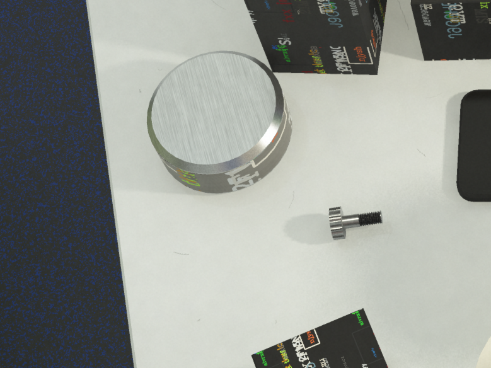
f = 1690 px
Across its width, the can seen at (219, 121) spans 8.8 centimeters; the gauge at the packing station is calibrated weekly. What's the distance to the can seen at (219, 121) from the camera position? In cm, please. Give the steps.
True size ≈ 8.8 cm (given)
Edge pixels: (155, 149), (283, 95)
Size in pixels = √((283 − 155)² + (149 − 95)²) = 139 px
Distance = focal length × true size / size in pixels = 1690 × 8.8 / 139 = 107.0 cm
